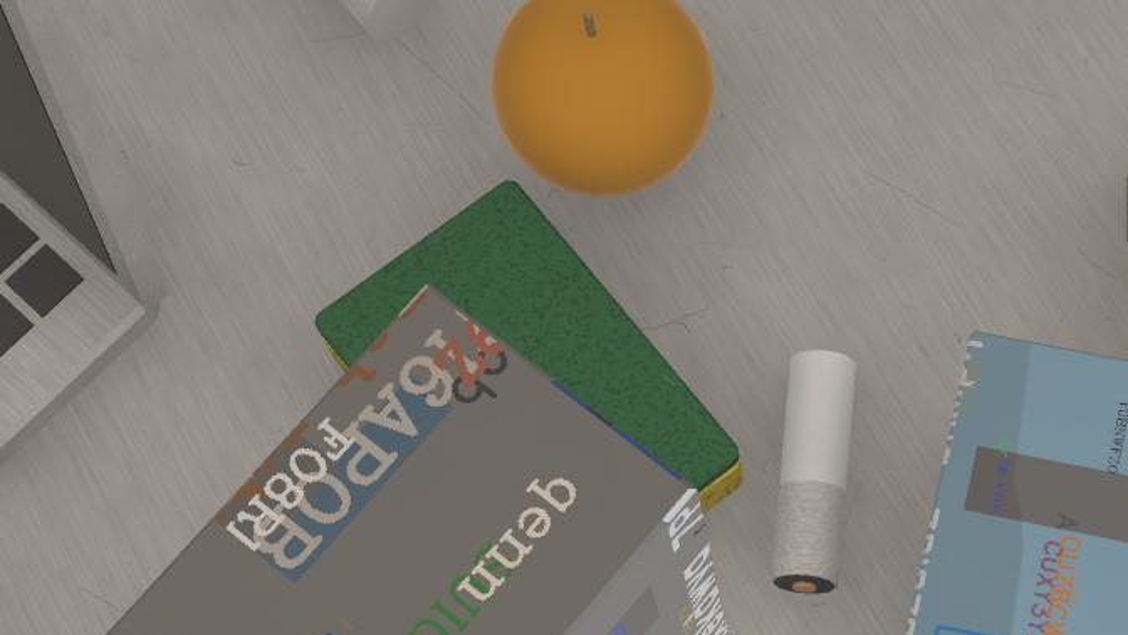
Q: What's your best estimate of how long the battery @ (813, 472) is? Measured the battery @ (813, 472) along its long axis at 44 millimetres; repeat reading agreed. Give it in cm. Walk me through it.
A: Real size ≈ 4.4 cm (given)
Answer: 4.4 cm
